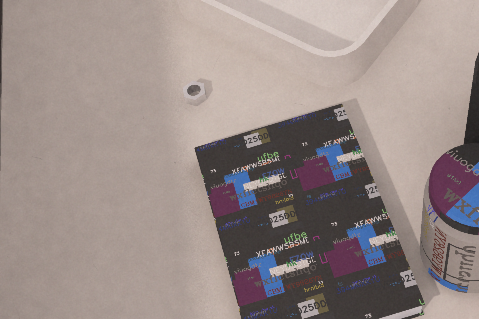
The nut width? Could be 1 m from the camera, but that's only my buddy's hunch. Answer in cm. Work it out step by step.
Depth ≈ 76.6 cm
Edges: (184, 94), (205, 92)
Size in pixels = √((205 − 184)² + (94 − 92)²) = 21 px
Focal length ≈ 850 px
True size = depth × size in pixels / focal length = 76.6 × 21 / 850 = 1.9 cm
